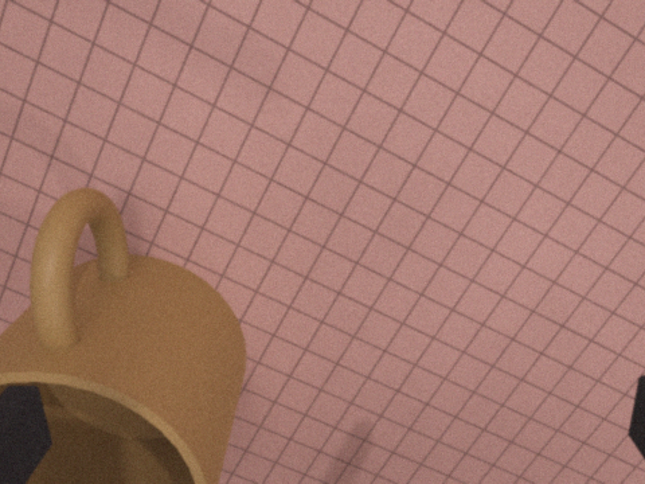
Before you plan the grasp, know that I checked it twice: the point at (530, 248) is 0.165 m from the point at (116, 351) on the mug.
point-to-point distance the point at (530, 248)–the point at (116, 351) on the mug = 0.165 m
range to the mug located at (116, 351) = 0.184 m
